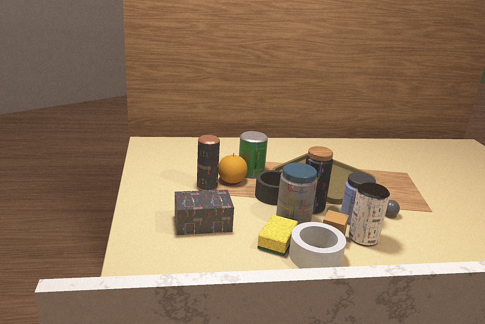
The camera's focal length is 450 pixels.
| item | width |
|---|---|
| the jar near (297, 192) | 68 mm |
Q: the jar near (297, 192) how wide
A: 68 mm
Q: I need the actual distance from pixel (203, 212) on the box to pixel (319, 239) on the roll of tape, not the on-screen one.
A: roughly 214 mm
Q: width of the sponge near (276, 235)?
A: roughly 53 mm
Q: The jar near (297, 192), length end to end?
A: roughly 108 mm
